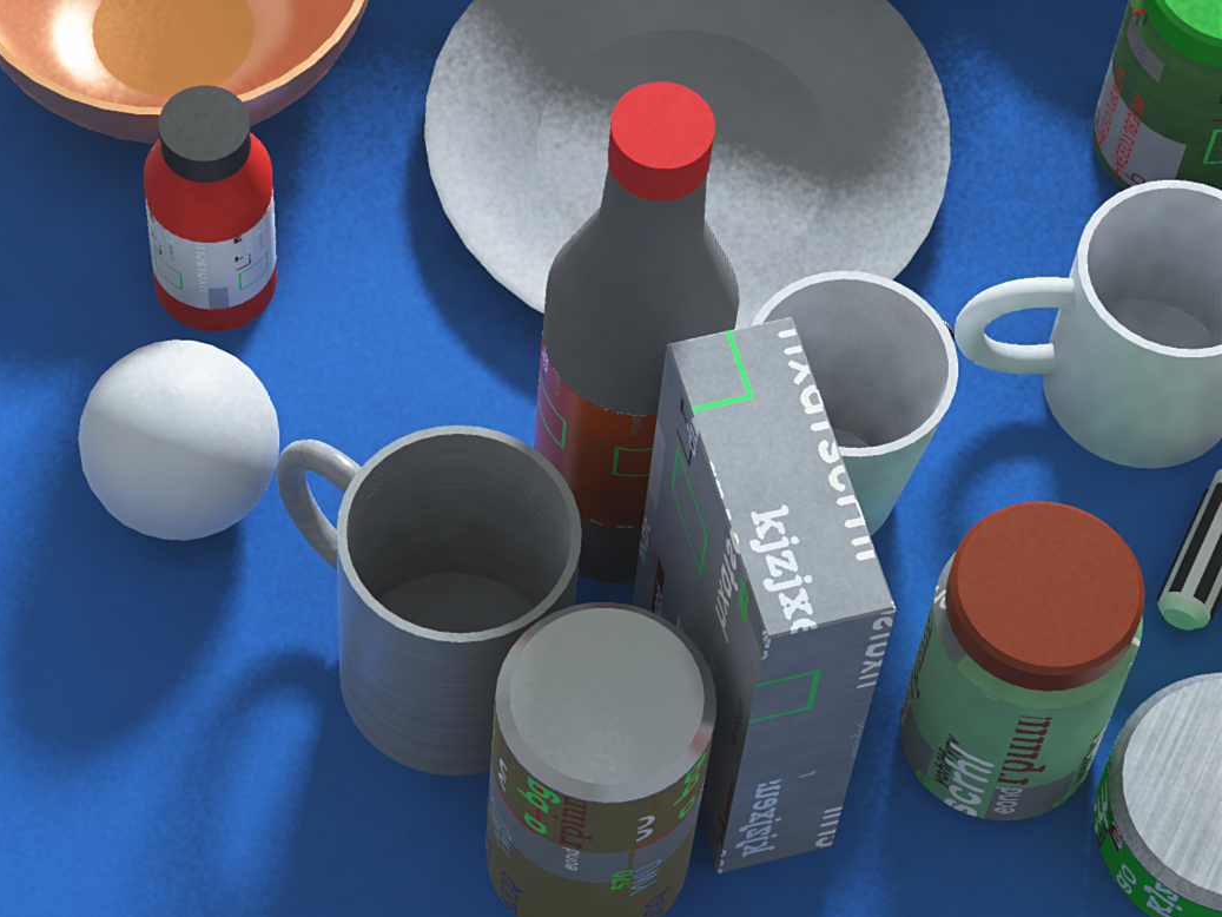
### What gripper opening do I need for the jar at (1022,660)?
2.5 in

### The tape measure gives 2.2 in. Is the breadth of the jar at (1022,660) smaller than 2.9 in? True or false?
true

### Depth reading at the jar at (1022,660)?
39.5 in

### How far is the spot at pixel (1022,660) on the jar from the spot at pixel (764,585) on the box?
3.7 in

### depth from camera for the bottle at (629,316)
39.4 in

